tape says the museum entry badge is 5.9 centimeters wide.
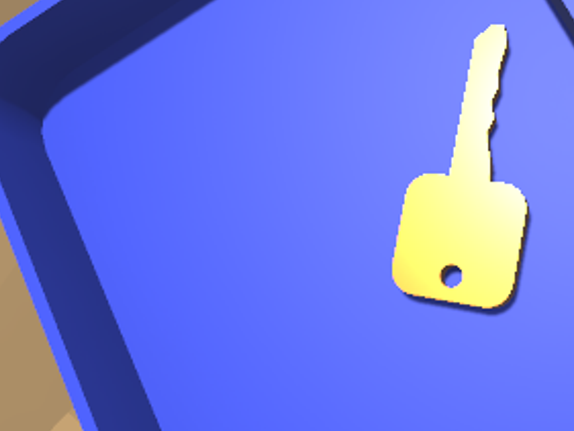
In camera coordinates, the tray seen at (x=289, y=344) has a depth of 18.7 centimeters.
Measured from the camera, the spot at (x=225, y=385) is 19 centimeters away.
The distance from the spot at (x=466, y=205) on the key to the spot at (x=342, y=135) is 2.8 centimeters.
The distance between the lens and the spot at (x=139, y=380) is 19.6 centimeters.
